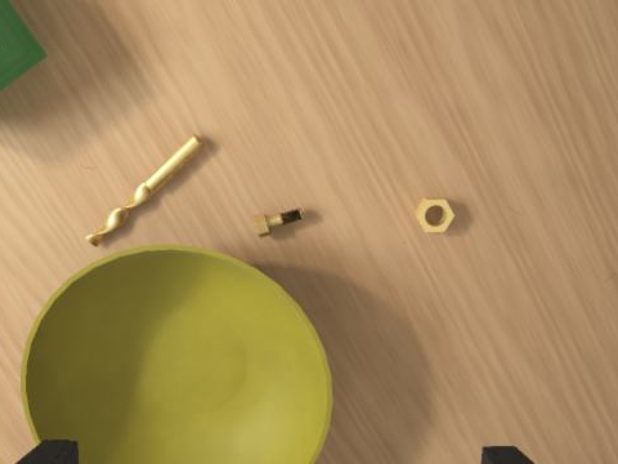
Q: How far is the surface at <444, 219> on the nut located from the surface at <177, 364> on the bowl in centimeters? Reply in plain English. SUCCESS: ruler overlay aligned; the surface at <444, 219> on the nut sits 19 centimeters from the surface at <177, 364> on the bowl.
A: Measured in 3D, the distance from the surface at <444, 219> on the nut to the surface at <177, 364> on the bowl is 19 centimeters.
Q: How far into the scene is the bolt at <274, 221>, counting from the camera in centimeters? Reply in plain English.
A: The scene depth at the bolt at <274, 221> is 35.6 centimeters.
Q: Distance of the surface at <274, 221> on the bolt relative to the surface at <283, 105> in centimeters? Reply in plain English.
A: Measured in 3D, the distance from the surface at <274, 221> on the bolt to the surface at <283, 105> is 6.8 centimeters.
